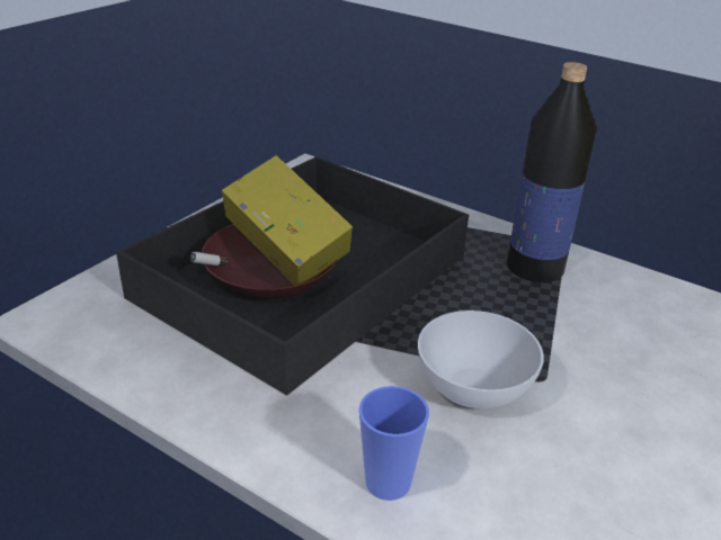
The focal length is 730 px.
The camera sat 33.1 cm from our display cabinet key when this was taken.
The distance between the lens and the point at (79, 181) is 328.8 cm.
